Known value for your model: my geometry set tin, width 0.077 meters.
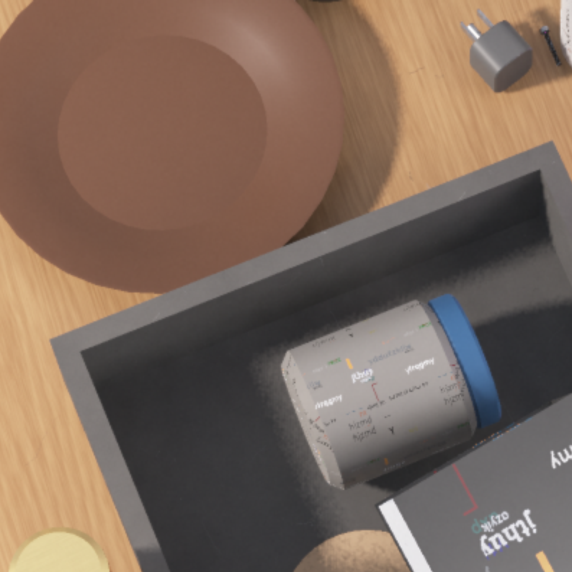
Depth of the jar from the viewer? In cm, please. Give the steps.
Actual span ≈ 10.7 cm
Edges: (301, 426), (483, 353)
Apparent span = √((483 - 301)² + (426 - 353)²) = 196 px
Focal length ≈ 3820 px
Distance = focal length · actual span / apparent span = 3820 · 10.7 / 196 = 208.5 cm
